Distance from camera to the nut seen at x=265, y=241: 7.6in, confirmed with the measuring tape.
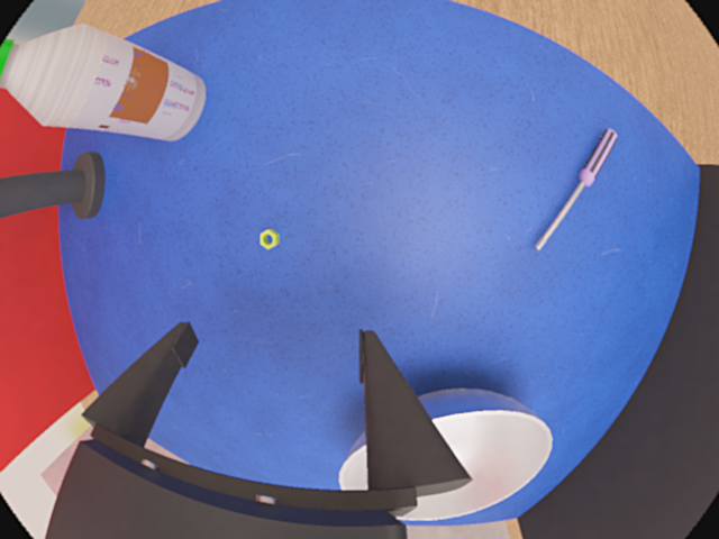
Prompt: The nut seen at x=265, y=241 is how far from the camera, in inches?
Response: 7.6in

